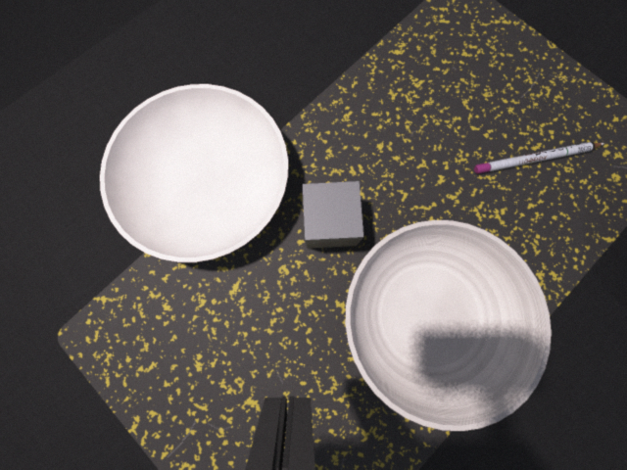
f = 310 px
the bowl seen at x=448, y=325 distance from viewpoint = 0.22 m
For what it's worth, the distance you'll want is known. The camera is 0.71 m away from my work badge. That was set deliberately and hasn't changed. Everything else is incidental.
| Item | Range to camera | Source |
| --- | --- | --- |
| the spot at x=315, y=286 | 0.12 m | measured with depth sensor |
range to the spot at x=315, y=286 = 0.12 m
